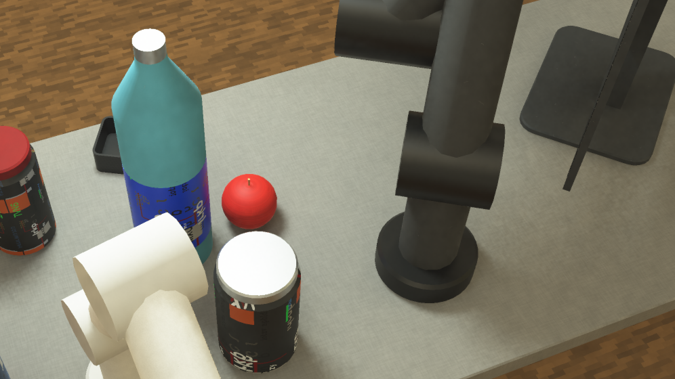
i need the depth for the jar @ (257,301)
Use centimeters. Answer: 88.2
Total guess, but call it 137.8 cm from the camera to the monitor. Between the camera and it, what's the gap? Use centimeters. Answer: 125.4
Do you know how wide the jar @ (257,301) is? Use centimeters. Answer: 8.1
